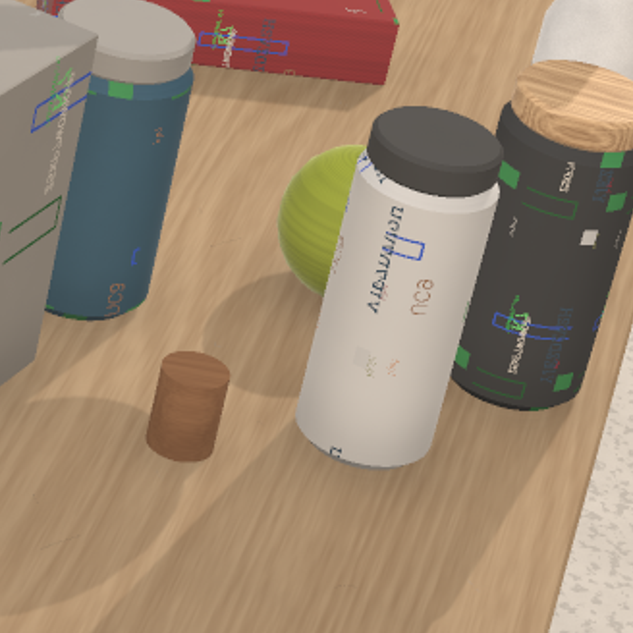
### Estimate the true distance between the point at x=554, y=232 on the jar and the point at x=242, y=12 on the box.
~0.34 m

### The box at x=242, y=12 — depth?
~1.69 m

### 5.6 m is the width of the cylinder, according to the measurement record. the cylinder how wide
Roughly 0.03 m. The 5.6 m figure must have the wrong number or unit.

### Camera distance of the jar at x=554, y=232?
~1.39 m

